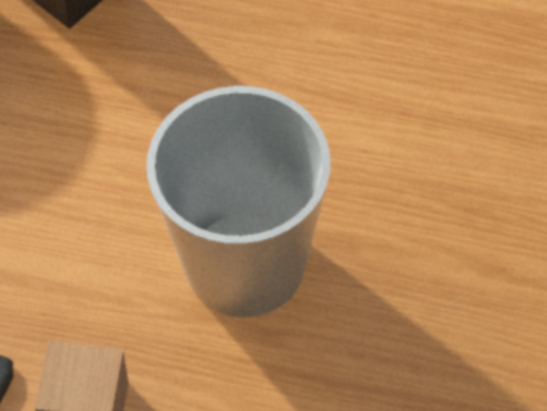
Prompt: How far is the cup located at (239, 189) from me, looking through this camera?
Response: I'd say 97.9 centimetres.

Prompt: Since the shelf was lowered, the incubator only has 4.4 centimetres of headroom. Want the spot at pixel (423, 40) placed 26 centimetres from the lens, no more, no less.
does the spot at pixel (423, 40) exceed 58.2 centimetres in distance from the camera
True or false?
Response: true

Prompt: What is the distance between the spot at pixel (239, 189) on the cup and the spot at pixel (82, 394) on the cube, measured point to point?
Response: Somewhere around 11.2 centimetres.

